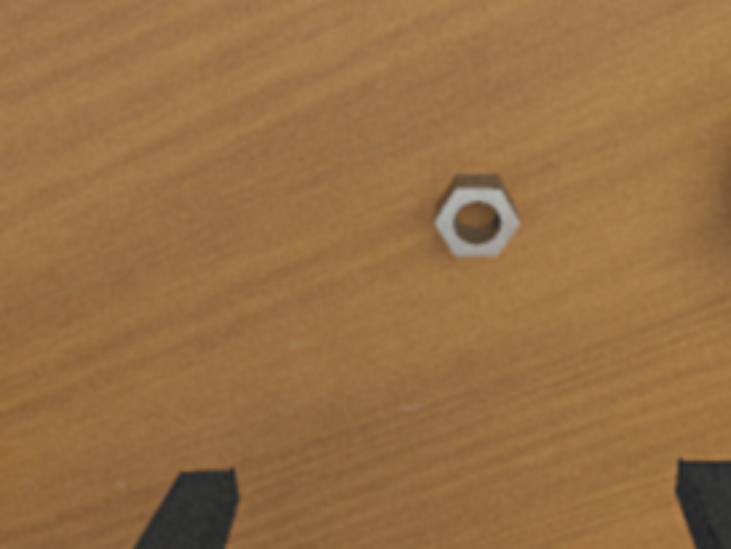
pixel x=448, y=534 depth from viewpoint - 23 cm
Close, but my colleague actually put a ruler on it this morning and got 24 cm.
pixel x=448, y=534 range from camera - 24 cm
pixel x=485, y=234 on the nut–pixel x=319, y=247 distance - 4 cm
